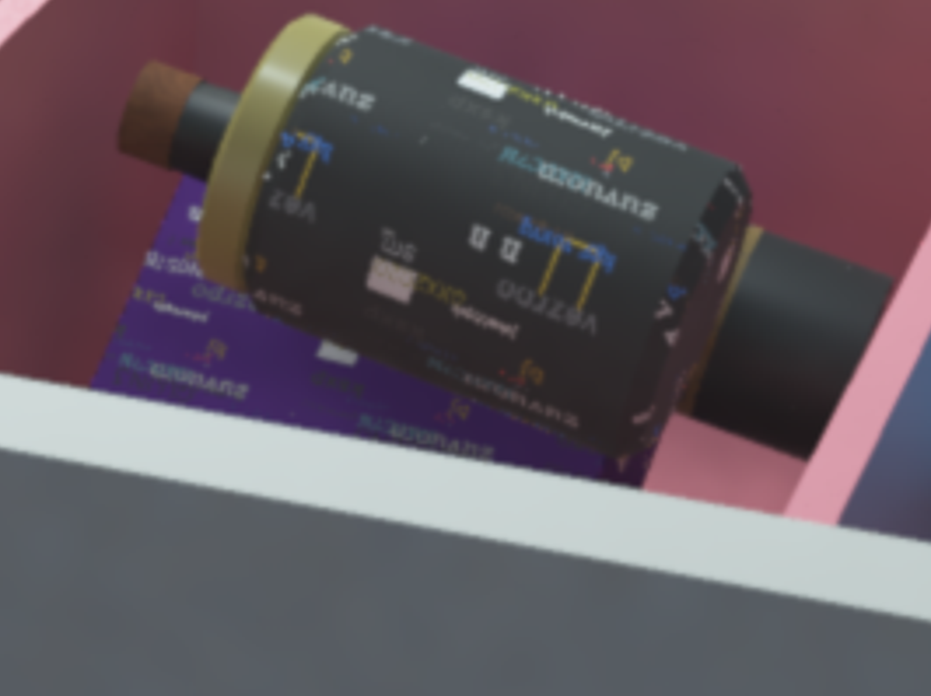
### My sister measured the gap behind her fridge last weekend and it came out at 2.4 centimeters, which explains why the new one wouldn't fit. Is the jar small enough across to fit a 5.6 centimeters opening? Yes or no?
no

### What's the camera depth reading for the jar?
I'd say 106.6 centimeters.

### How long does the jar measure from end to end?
Roughly 14.5 centimeters at its longest.

